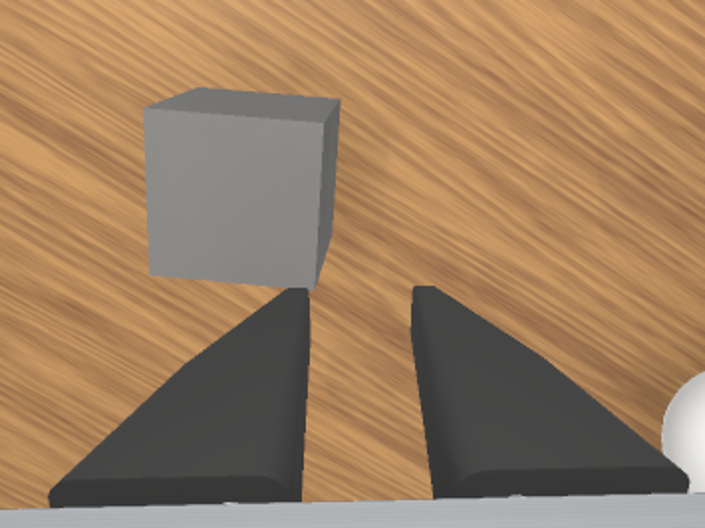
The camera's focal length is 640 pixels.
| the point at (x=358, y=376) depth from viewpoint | 20.5cm |
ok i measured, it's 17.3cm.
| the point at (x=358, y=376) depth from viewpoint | 17.3cm |
